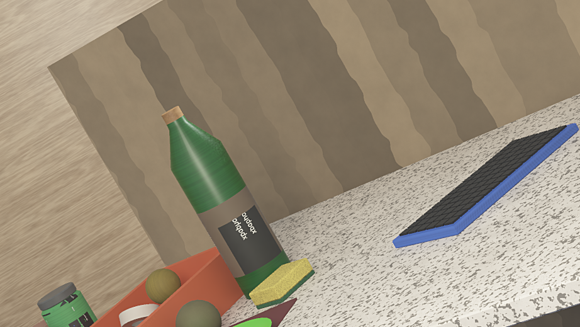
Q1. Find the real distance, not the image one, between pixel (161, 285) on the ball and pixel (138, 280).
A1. 7.5ft.

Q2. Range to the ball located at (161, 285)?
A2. 6.9ft.

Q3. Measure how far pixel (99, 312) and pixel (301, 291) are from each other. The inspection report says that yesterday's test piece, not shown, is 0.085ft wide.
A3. 8.2ft.

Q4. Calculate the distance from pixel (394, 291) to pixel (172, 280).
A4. 1.7ft.

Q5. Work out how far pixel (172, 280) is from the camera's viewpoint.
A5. 6.9ft.

